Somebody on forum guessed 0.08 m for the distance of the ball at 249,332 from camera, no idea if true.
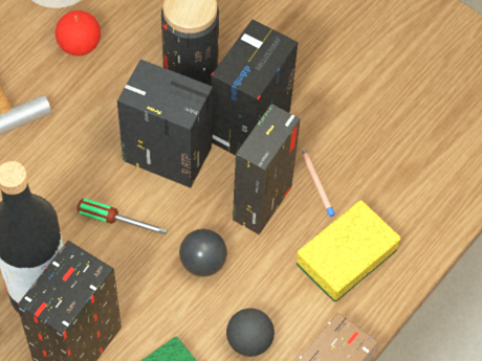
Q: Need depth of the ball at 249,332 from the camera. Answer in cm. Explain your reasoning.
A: True size ~ 5.5 cm
Opposite edges: (226, 332), (274, 332)
Apparent size = 274 - 226 = 48 px
Focal length ~ 1400 px
Depth = focal length * true size / apparent size = 1400 * 5.5 / 48 = 160.4 cm
